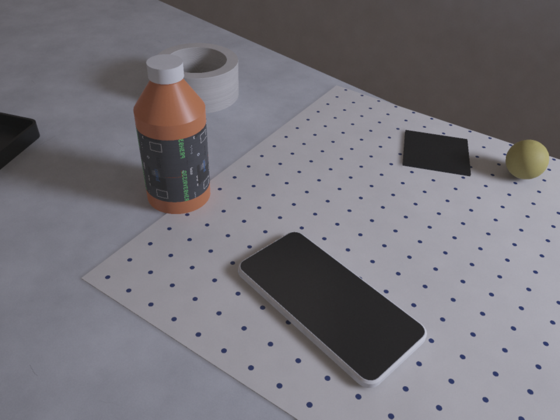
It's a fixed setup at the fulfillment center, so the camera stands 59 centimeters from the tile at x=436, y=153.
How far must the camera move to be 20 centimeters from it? 39 centimeters
